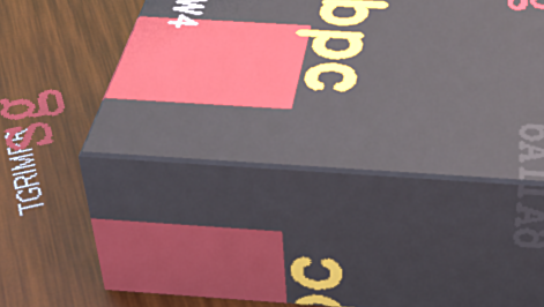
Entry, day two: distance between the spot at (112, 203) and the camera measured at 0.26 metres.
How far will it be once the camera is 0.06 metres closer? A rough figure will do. 0.2 metres
